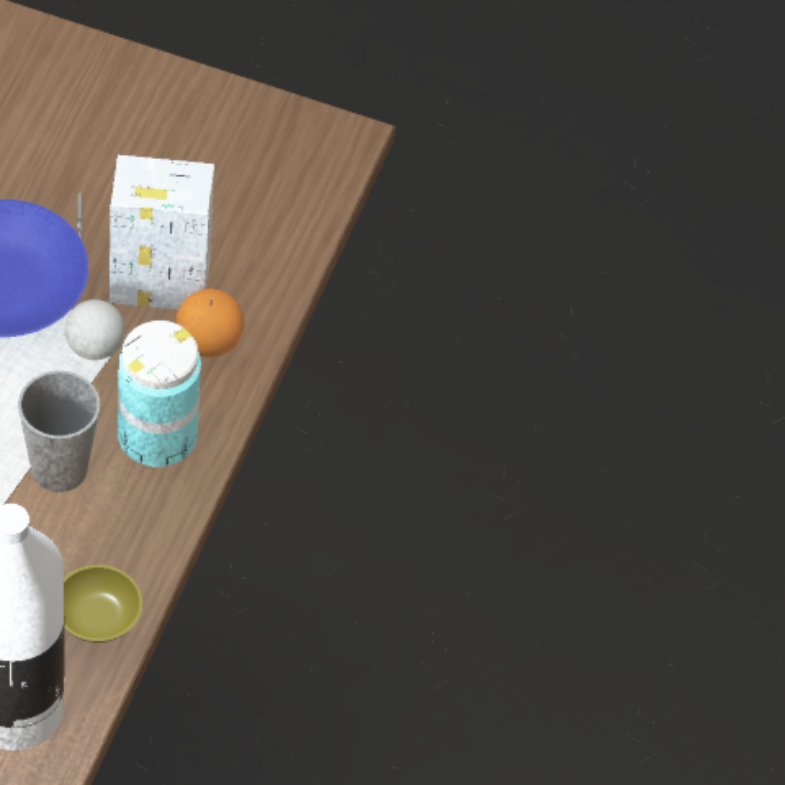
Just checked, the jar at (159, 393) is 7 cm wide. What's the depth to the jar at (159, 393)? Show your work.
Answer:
Actual size: about 7.0 cm (given)
Endpoints: (118, 392), (198, 395)
Size in the image = sqrt((198 - 118)^2 + (395 - 392)^2) = 80 px
Focal length: about 4060 px
Distance = focal length * actual size / size in the image = 4060 * 7.0 / 80 = 355.2 cm
